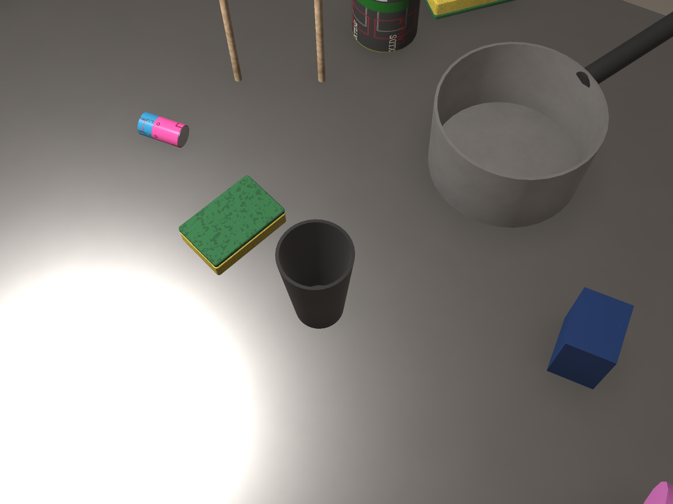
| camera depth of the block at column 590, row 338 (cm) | 66.8 |
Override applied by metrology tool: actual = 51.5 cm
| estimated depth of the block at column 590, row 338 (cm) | 51.5 |
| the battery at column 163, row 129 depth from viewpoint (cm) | 64.6 |
